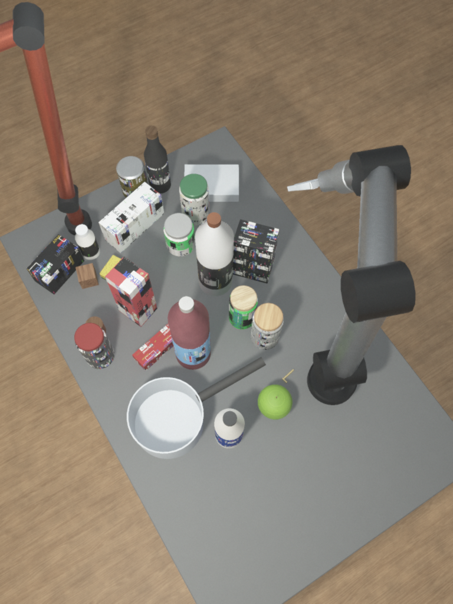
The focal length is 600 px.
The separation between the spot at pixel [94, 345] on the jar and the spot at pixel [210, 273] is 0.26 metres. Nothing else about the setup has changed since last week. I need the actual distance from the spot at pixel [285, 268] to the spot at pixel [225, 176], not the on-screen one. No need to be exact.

0.25 metres

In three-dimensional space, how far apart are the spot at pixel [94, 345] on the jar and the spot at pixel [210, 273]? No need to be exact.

0.26 metres

